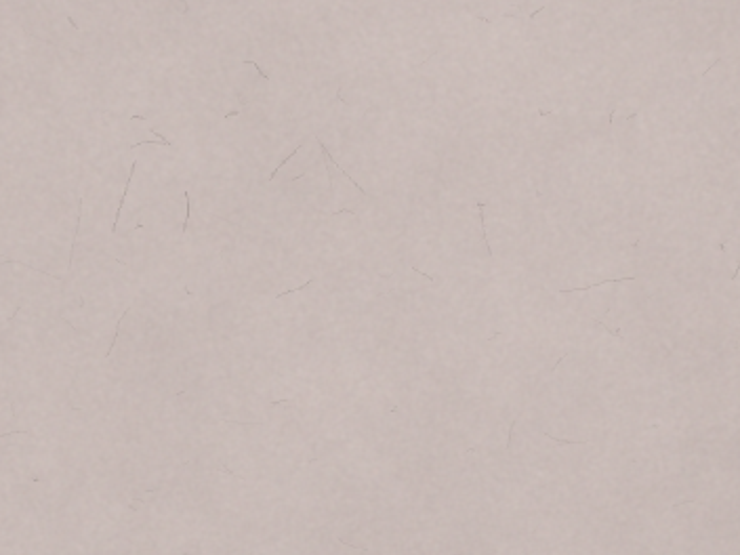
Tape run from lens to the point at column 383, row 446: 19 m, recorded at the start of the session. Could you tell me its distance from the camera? I think there's been a mix-up: it looks like 19 cm, not 19 m.
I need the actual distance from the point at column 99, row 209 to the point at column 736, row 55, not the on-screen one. 6 cm
